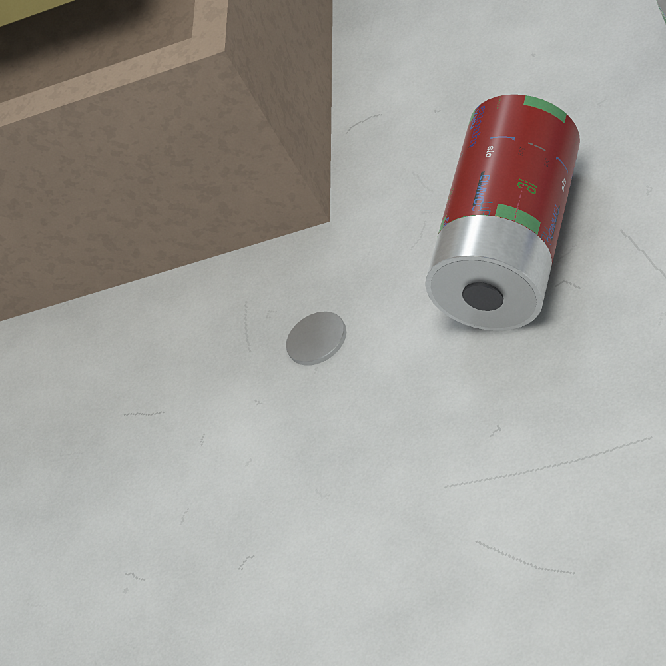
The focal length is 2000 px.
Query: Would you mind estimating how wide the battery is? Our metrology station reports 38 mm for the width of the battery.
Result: The battery has a width of 38 mm.
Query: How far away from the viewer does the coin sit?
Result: The camera is separated from the coin by 690 mm.
